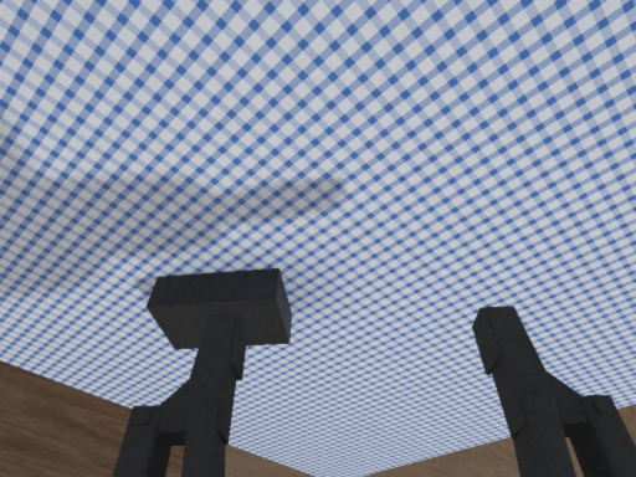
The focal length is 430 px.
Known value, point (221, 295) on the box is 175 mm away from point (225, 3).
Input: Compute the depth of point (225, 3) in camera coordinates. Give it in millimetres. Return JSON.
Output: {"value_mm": 181}
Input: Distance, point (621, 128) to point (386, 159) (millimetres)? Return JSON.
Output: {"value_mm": 119}
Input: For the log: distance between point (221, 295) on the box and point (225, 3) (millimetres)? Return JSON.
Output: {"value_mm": 175}
